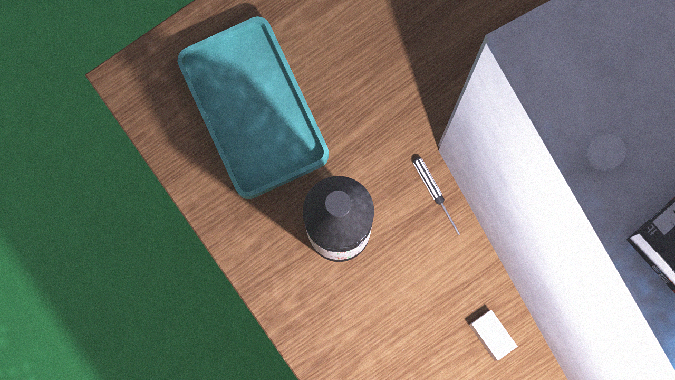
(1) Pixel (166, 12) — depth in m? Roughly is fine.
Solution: ~2.75 m
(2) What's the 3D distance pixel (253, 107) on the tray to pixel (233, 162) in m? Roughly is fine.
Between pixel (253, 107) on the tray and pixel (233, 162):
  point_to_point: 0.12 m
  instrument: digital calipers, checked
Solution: 0.12 m
